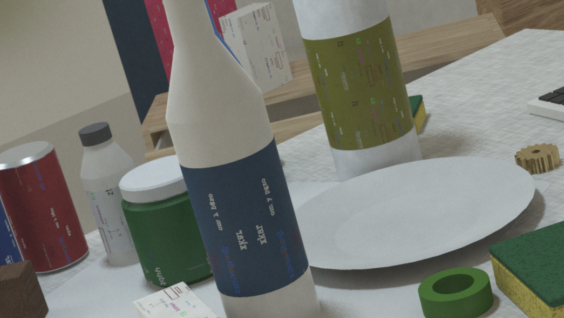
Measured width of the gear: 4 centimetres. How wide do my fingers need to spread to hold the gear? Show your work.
Real size ≈ 4.0 cm (from the question)
Answer: 4.0 cm
